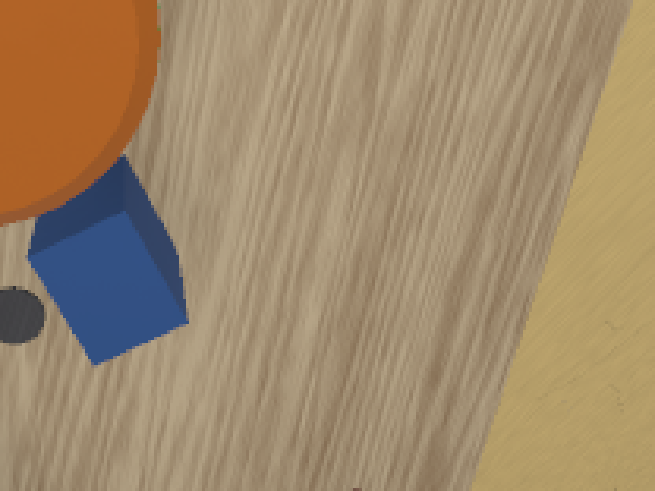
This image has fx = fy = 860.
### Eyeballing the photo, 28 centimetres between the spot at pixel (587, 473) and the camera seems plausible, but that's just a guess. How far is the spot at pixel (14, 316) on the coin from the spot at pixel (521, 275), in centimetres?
17.2

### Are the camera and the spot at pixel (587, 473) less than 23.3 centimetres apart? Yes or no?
no

